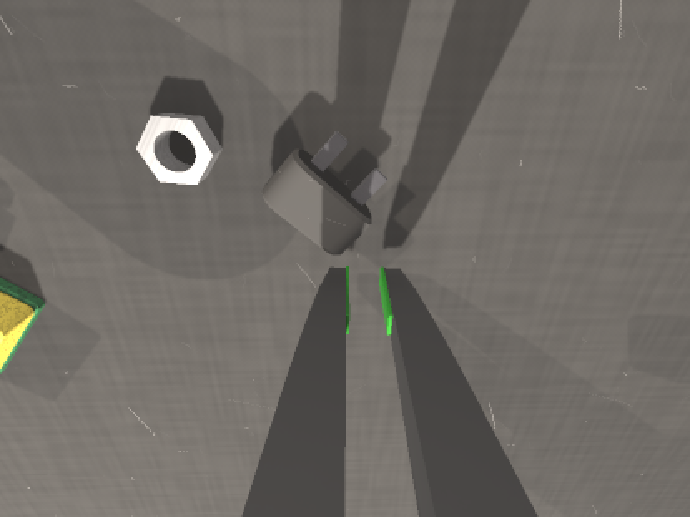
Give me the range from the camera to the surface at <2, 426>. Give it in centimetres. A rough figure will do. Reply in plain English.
Close to 22cm.
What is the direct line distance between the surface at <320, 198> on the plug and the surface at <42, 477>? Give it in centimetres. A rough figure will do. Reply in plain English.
Roughly 30cm in a straight line.
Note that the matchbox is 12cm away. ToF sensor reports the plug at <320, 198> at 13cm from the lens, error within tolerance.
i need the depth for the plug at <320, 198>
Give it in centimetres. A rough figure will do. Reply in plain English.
According to the information above, 13cm.
